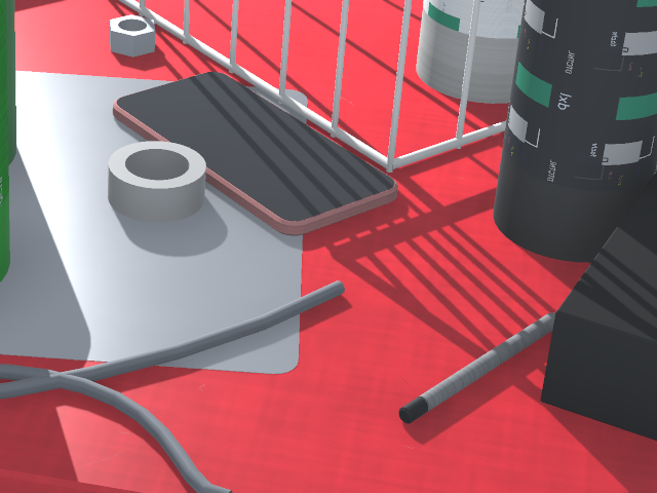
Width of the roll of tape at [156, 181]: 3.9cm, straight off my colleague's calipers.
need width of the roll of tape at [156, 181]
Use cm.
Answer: 3.9
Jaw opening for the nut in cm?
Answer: 2.1
